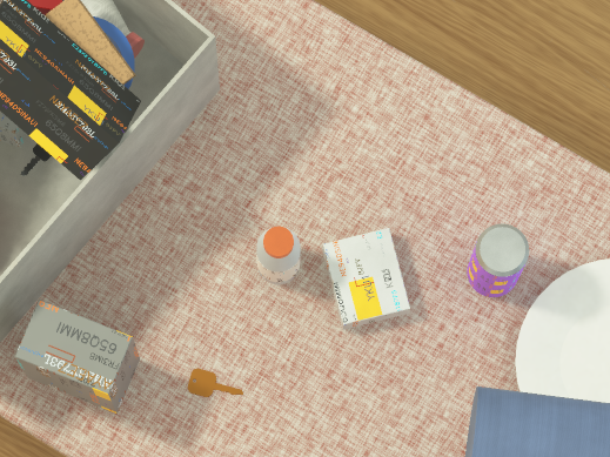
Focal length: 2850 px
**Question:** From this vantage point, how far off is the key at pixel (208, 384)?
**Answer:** Approximately 2.91 m

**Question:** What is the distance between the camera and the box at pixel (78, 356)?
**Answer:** Approximately 2.77 m

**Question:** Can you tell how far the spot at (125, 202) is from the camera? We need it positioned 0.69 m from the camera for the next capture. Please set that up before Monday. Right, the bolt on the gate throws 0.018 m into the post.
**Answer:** Approximately 2.95 m

